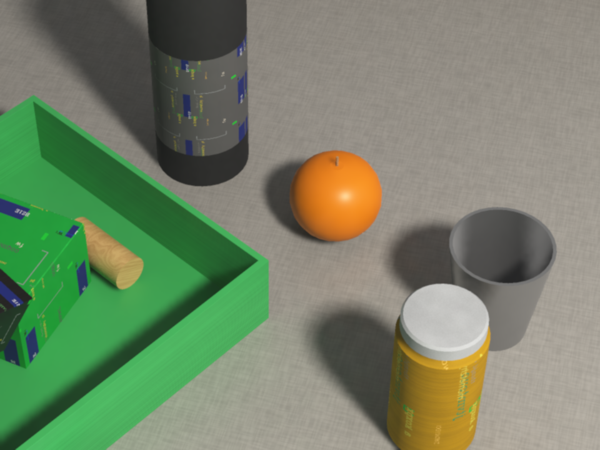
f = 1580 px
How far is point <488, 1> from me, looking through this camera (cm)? 168.7 cm.
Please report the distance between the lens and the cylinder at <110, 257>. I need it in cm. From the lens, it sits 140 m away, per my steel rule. About 138.2 cm, going by the photo. Is 140 m a typo?
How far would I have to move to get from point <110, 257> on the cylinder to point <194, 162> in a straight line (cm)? 13.9 cm.
